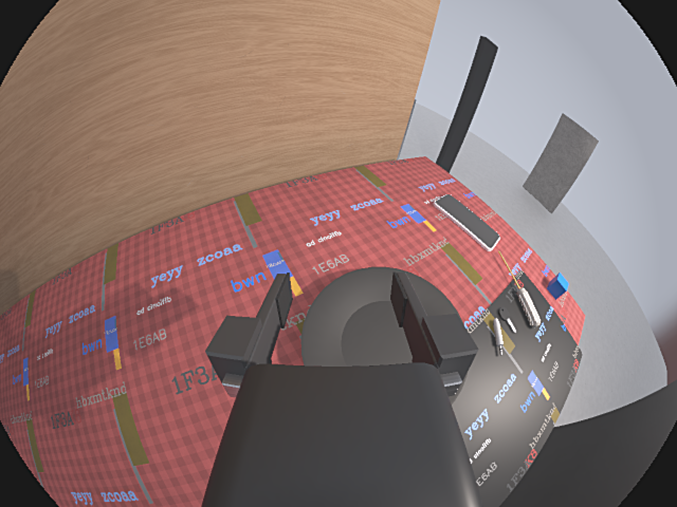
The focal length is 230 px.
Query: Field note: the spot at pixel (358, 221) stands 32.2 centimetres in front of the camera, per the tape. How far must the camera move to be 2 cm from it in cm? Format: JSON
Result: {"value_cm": 30.2}
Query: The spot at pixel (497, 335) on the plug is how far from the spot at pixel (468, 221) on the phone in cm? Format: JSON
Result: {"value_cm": 20.3}
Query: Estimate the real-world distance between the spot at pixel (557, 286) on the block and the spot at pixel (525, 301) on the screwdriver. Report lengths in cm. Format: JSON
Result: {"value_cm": 11}
